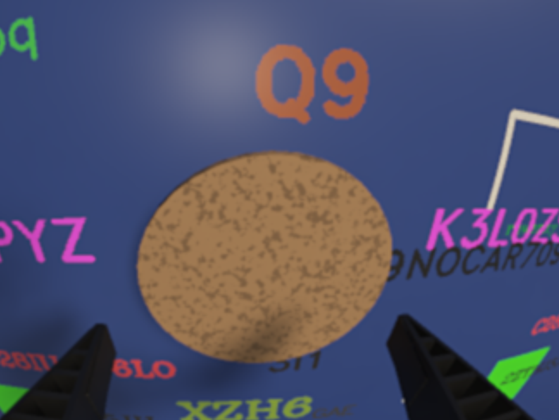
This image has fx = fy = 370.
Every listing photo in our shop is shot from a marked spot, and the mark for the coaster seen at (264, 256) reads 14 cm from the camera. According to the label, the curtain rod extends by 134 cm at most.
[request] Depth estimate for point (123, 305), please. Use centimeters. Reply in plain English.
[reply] Depth: 15 cm.
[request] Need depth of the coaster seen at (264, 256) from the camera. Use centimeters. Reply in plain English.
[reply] Using the given value, 14 cm.
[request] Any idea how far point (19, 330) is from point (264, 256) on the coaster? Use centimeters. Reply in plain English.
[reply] Straight line: 13 cm.
